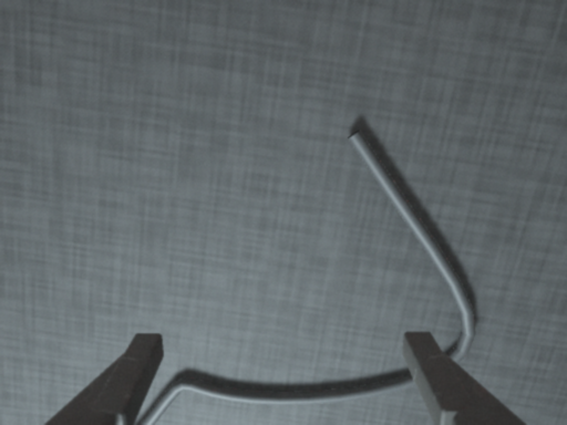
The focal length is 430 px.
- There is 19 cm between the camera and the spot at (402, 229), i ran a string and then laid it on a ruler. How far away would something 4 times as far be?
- 76 cm
